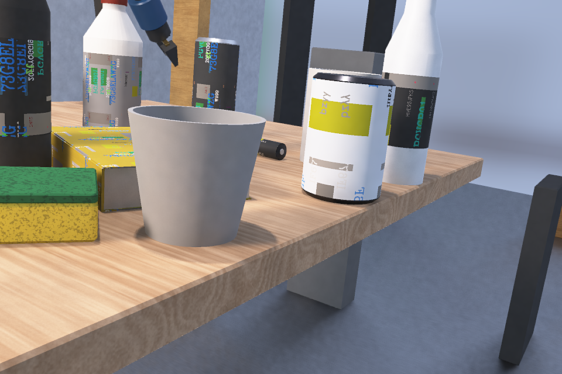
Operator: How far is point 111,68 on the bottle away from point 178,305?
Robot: approx. 16.8 inches
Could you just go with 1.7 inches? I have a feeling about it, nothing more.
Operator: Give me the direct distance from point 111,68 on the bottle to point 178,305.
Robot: approx. 16.8 inches
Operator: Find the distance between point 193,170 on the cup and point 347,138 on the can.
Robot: approx. 7.1 inches
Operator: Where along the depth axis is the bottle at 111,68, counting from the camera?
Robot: approx. 24.7 inches
